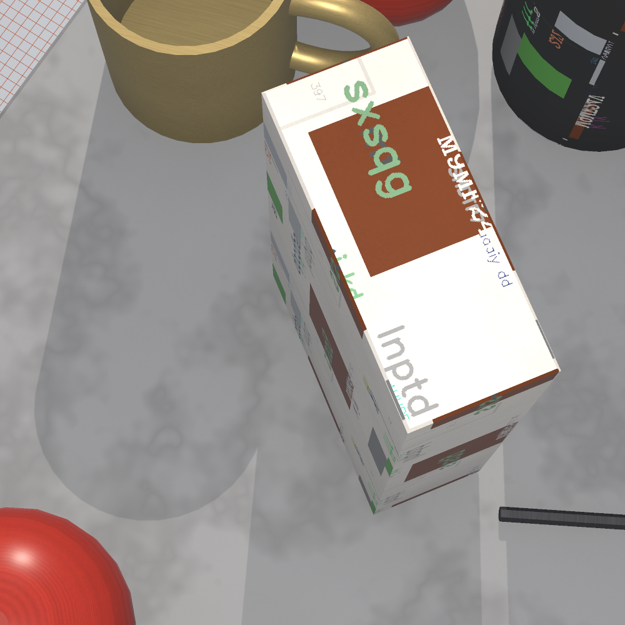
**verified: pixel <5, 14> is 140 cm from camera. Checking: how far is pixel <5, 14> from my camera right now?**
Based on your figure, 140 cm.

